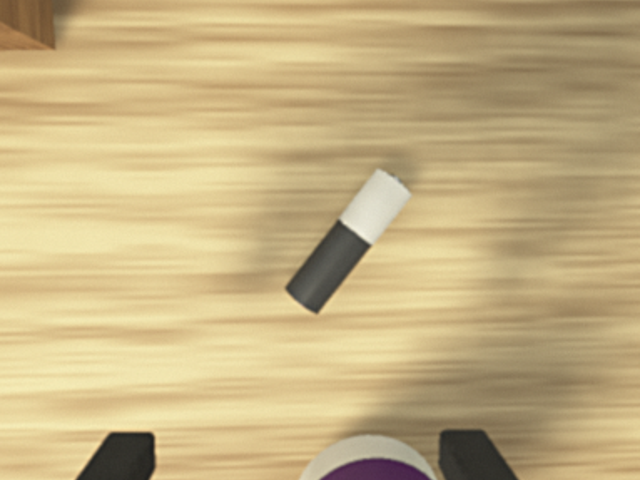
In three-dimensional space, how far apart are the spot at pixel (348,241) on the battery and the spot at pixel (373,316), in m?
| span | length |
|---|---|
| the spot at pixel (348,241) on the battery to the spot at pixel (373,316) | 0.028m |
0.028m
